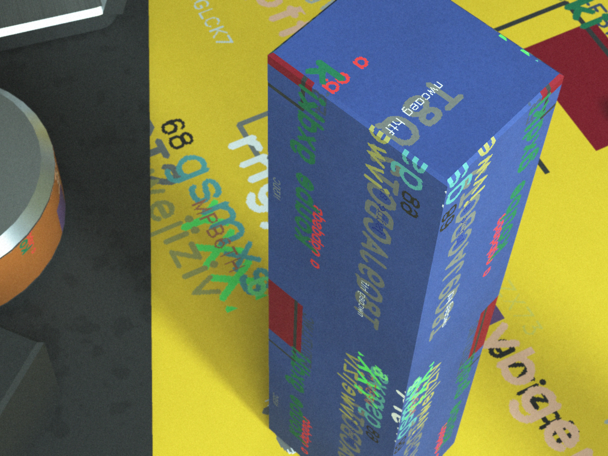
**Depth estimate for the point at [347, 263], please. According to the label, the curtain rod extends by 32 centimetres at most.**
approximately 29.9 centimetres

